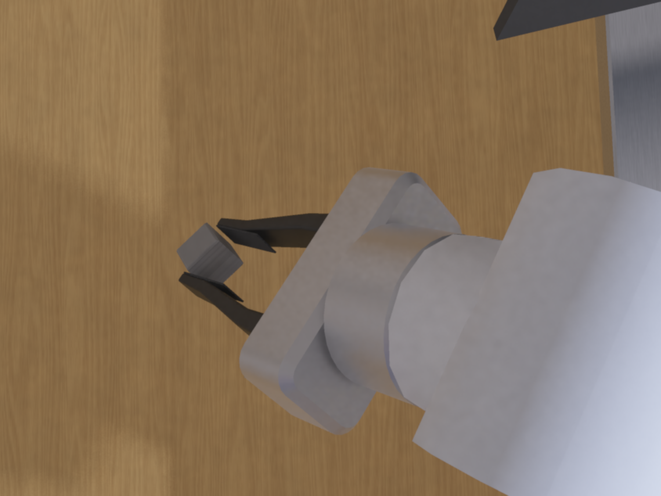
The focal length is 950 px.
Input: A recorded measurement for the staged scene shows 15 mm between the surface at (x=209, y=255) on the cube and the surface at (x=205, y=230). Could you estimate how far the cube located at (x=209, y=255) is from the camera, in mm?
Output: Depth: 440 mm.
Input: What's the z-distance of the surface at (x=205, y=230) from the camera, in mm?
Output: The camera is 449 mm from the surface at (x=205, y=230).
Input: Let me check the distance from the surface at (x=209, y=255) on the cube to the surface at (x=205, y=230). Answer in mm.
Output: It comes to 15 mm.
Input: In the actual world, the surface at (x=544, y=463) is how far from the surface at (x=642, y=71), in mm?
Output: It comes to 366 mm.
